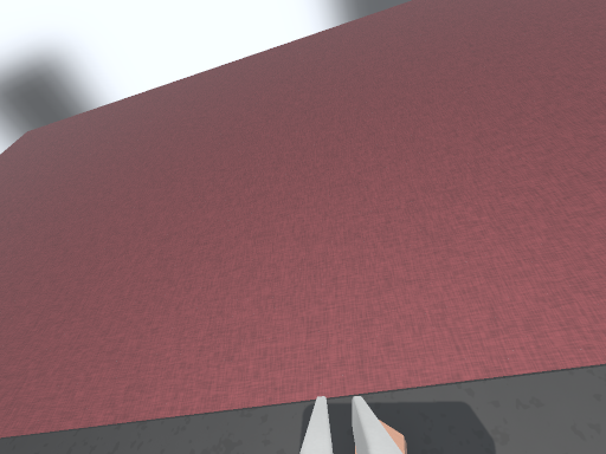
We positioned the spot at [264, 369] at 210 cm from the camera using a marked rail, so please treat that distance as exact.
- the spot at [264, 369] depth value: 210 cm
